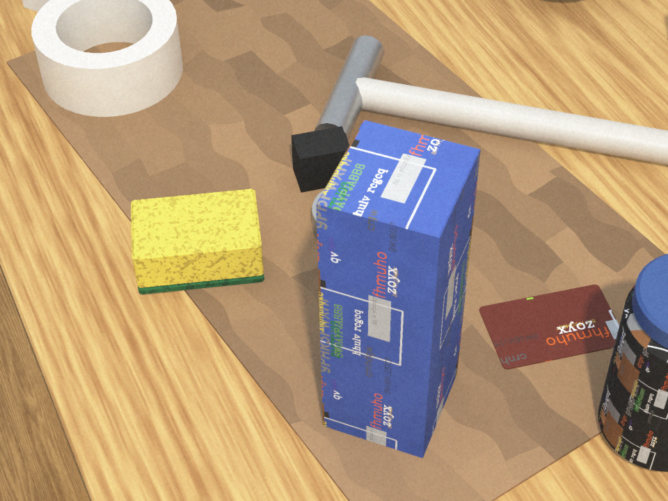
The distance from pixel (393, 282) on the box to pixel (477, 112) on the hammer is 32.3cm.
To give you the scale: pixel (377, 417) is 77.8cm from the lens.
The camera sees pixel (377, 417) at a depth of 77.8cm.
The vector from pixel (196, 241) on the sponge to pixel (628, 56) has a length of 44.1cm.
